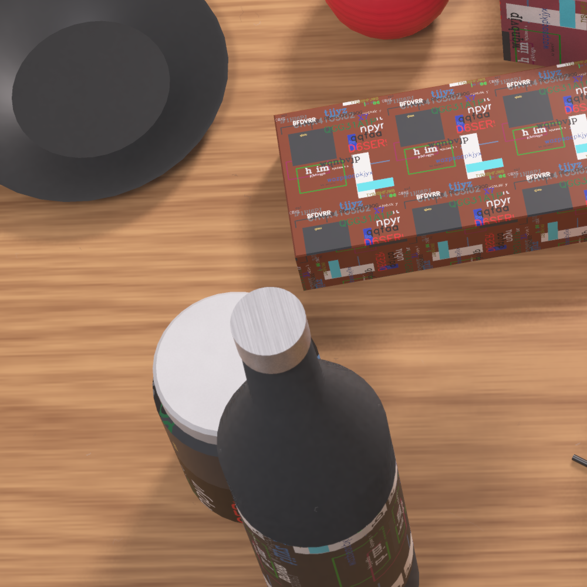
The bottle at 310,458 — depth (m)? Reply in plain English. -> Its depth is about 0.935 m.
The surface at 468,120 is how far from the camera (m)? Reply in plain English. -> Around 1.206 m.
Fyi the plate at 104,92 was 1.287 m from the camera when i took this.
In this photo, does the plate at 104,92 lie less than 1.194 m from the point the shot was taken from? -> no
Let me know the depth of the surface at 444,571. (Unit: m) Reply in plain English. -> It's 1.134 m away.
